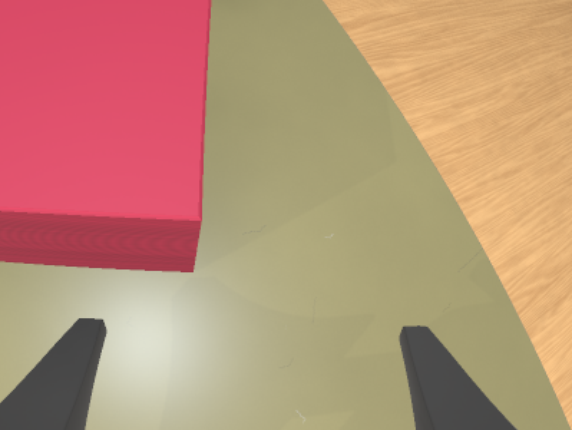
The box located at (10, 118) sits 98mm from the camera.
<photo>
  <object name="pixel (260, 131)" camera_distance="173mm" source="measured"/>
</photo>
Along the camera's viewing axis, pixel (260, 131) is 173mm out.
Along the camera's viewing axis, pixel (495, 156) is 1066mm out.
